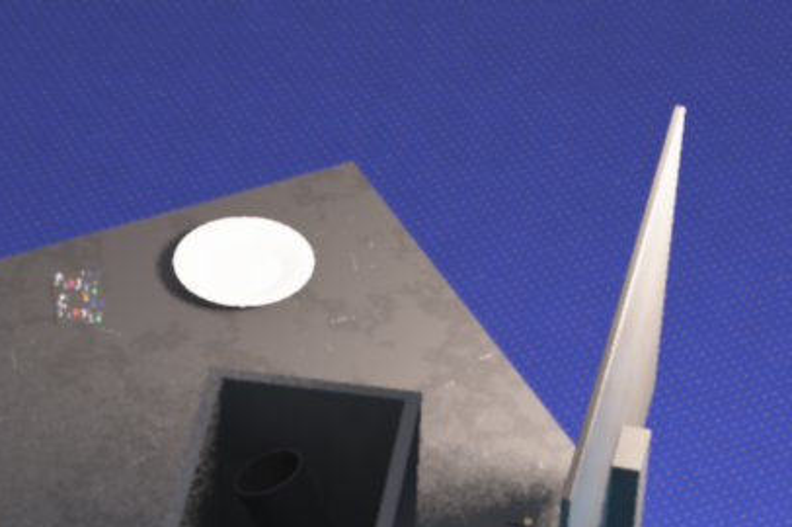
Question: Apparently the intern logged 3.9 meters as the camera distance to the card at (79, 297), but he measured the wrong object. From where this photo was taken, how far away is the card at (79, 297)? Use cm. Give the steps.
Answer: Real size: about 5.2 cm
Edges: (55, 300), (104, 294)
Size in the image = sqrt((104 - 55)^2 + (300 - 294)^2) = 49 px
Focal length: about 3500 px
Depth = focal length * real size / size in the image = 3500 * 5.2 / 49 = 371.4 cm
